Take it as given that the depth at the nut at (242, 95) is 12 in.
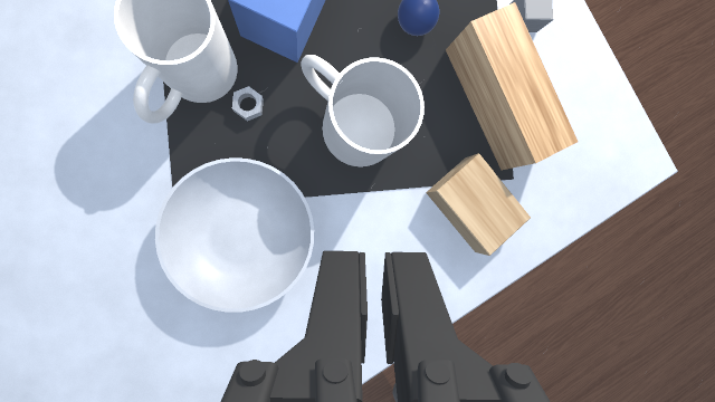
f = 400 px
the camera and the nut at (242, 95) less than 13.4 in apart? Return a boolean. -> True
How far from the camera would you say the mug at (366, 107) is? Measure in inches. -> 12.7 in.
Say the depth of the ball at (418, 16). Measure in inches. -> It's 11.9 in away.
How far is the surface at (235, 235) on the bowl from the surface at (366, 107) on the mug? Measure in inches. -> It comes to 5.6 in.
